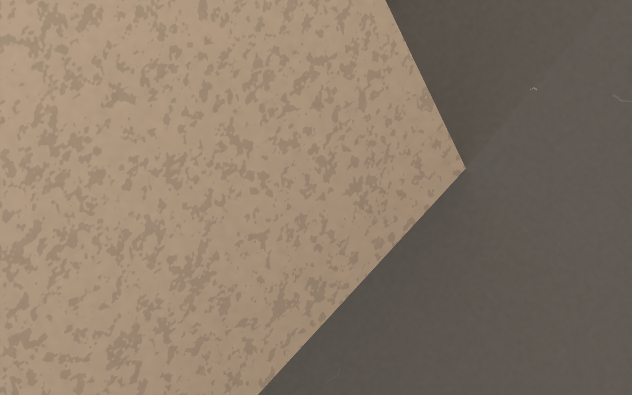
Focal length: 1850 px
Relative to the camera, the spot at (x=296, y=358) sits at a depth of 0.505 metres.
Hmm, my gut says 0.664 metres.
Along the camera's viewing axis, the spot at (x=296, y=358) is 0.505 metres out.
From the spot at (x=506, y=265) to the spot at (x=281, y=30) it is 0.09 metres.
